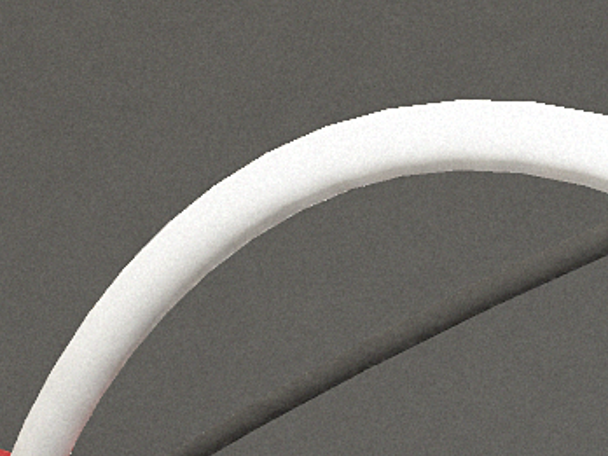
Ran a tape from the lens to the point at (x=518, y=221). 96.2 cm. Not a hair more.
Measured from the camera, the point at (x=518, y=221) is 96.2 cm away.
